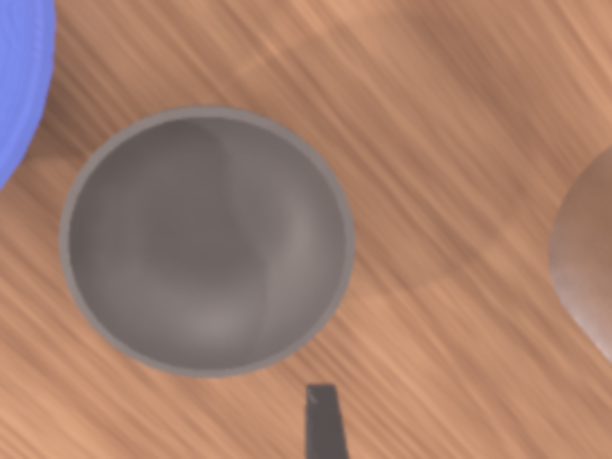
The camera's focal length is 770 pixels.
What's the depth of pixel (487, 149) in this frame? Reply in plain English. Close to 26.8 cm.
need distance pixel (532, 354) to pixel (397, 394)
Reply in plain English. About 5.2 cm, straight-line.
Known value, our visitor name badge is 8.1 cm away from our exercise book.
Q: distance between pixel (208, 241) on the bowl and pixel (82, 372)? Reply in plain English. They're about 7.4 cm apart.
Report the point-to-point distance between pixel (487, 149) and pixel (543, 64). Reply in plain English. It comes to 3.2 cm.
